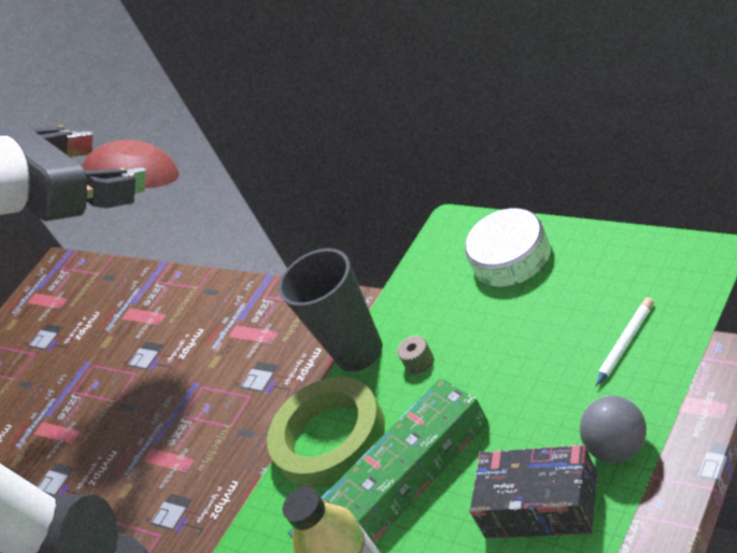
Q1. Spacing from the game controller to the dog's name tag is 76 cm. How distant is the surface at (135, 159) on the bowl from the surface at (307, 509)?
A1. 42 cm

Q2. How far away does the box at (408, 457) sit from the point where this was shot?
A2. 103 cm

